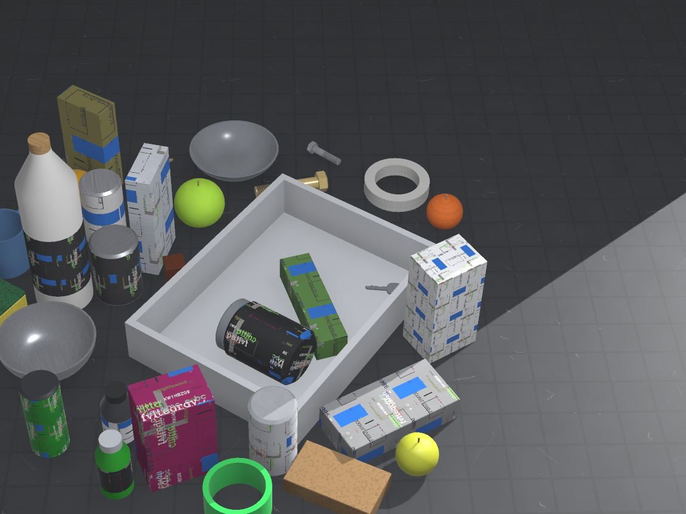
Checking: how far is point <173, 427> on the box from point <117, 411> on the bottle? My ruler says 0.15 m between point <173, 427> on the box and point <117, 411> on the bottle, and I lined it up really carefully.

You said it's 0.15 m.

